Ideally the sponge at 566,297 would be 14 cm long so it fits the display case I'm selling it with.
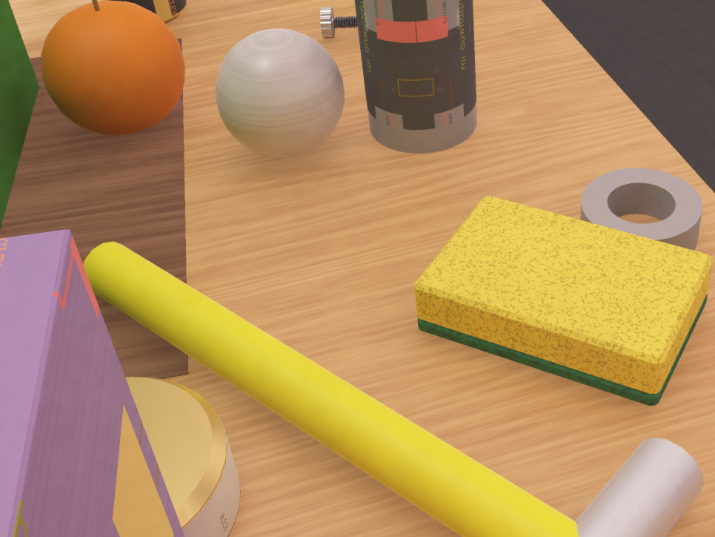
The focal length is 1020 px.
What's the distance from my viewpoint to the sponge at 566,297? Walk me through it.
Actual size ≈ 11.2 cm
Edge pixels: (440, 252), (690, 334)
Size in the image = sqrt((690 - 440)^2 + (334 - 252)^2) = 263 px
Distance from the camera = focal length * actual size / size in the image = 1020 * 11.2 / 263 = 43.4 cm
